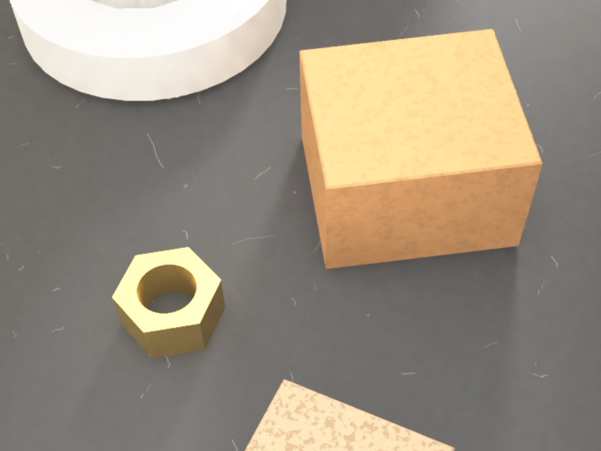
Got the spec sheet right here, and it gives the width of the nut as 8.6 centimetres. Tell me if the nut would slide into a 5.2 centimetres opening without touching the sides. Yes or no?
no
